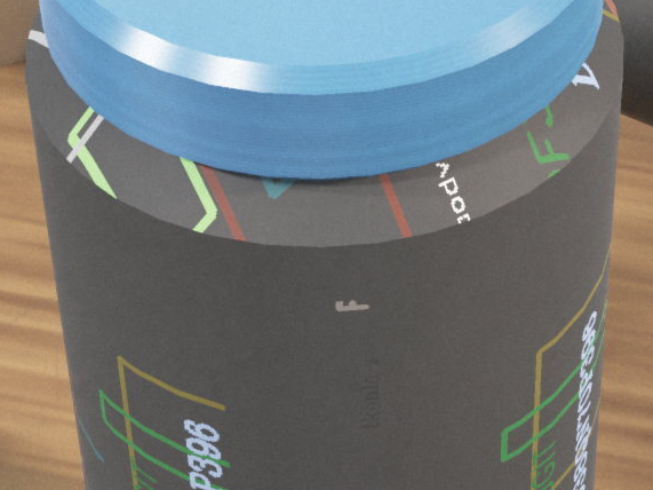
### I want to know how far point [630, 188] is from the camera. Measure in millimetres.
451 mm

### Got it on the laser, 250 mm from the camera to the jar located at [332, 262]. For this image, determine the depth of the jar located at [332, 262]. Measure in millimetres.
250 mm

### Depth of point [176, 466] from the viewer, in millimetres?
279 mm

